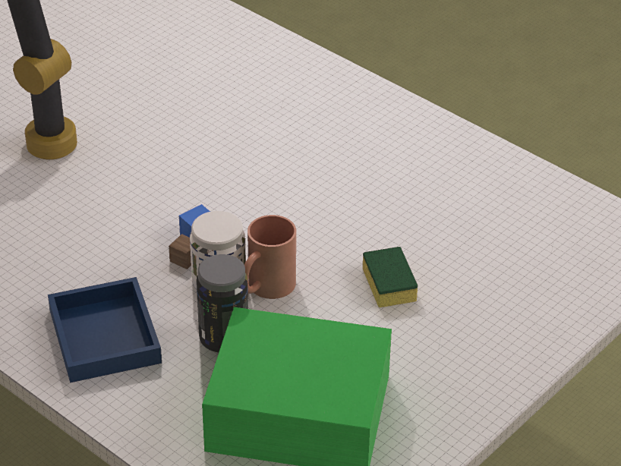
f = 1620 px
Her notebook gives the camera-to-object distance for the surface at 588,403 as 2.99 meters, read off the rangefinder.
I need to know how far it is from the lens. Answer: 2.99 meters.
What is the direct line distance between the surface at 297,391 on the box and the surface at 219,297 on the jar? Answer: 0.18 meters.
